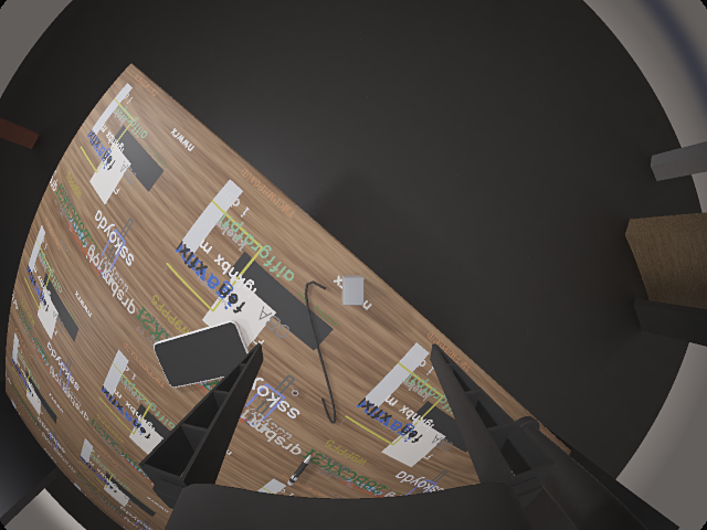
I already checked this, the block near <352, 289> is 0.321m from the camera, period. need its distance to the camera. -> 0.321m.
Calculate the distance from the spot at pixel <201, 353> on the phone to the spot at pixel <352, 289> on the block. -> It comes to 0.237m.
